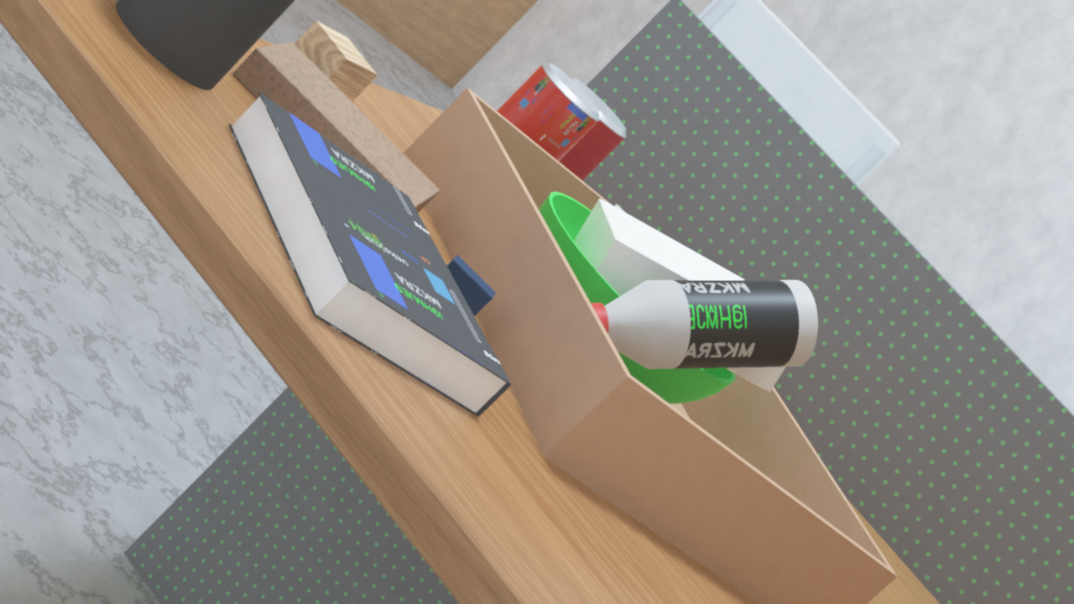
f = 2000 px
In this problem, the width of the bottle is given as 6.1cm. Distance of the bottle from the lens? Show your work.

True size ≈ 6.1 cm (as stated)
Edges: (704, 280), (704, 367)
Apparent size = 367 − 280 = 87 px
Depth = focal length × true size ÷ apparent size = 2000 × 6.1 ÷ 87 = 140.2 cm
